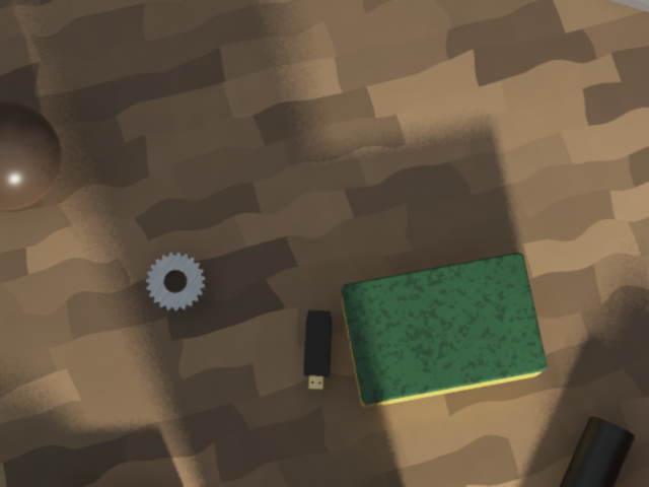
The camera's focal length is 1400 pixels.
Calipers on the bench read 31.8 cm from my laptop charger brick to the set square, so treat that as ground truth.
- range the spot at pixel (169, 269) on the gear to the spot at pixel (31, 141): 9.7 cm
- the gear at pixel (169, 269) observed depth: 73.8 cm
